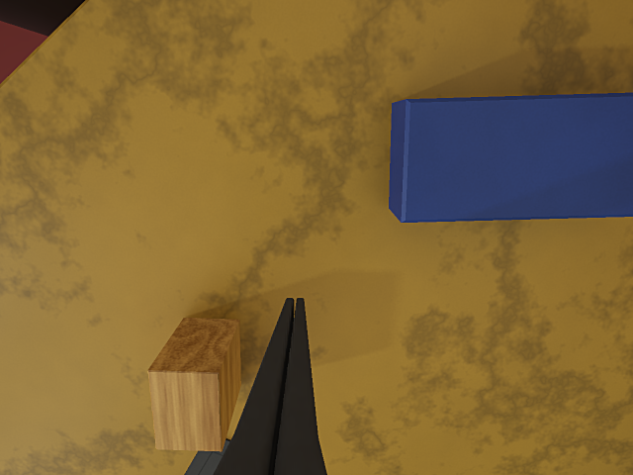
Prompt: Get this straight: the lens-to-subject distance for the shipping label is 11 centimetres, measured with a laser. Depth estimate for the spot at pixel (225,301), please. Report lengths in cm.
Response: 17.5 centimetres.

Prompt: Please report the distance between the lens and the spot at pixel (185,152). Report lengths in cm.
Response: 15.5 centimetres.

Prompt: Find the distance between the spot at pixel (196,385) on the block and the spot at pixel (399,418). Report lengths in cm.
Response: 11 centimetres.

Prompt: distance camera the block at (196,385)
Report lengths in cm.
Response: 14.1 centimetres.

